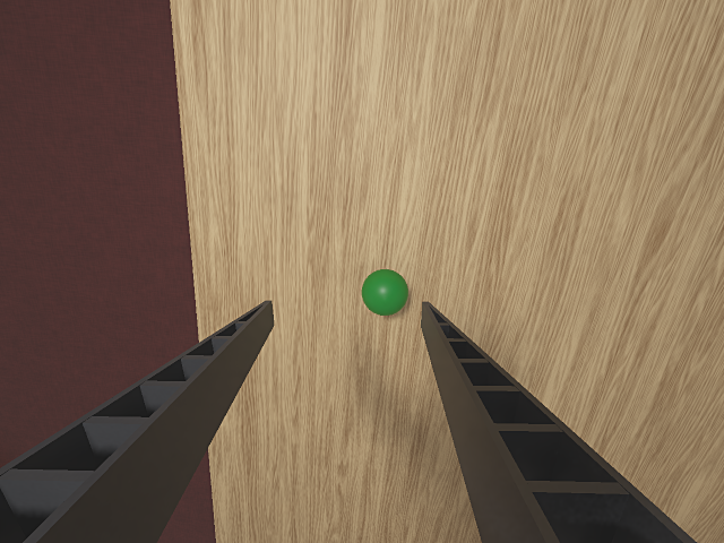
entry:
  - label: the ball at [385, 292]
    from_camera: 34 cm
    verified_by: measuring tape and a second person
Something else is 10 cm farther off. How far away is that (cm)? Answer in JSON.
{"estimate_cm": 44}
